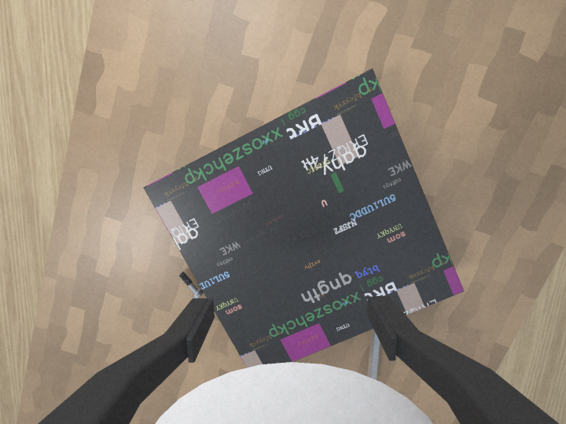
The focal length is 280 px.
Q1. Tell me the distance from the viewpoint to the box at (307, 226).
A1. 19 cm

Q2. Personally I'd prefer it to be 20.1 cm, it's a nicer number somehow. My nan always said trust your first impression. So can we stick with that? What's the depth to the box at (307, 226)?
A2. 19 cm

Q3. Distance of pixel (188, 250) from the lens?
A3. 19.6 cm

